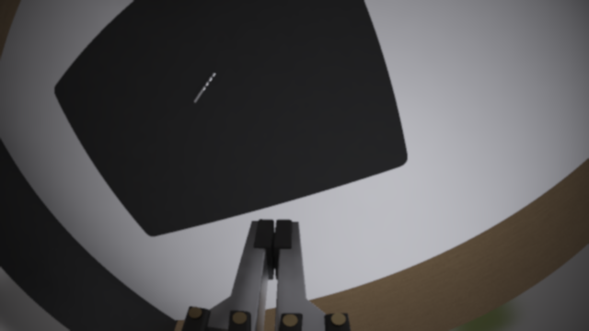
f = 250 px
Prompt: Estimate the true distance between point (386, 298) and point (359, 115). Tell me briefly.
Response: It's about 249.5 centimeters.

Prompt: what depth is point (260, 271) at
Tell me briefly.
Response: Looks like 8.9 centimeters.

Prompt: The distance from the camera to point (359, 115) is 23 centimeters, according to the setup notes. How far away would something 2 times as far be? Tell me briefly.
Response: Going by the figure you gave, it's 46 centimeters.

